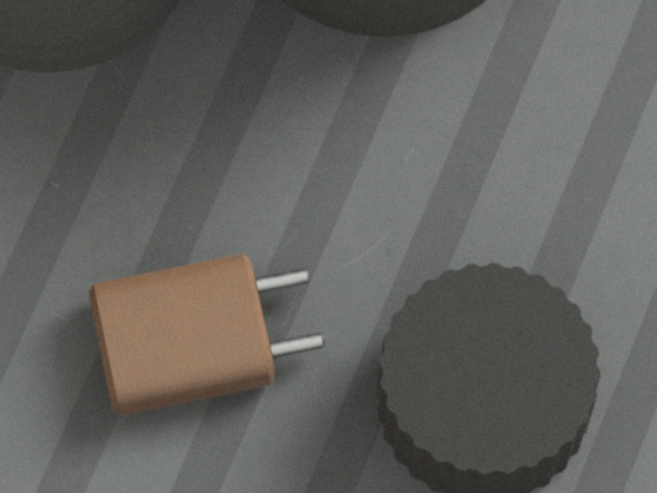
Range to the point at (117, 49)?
99.2 cm

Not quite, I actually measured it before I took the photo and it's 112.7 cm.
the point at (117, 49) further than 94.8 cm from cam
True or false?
true

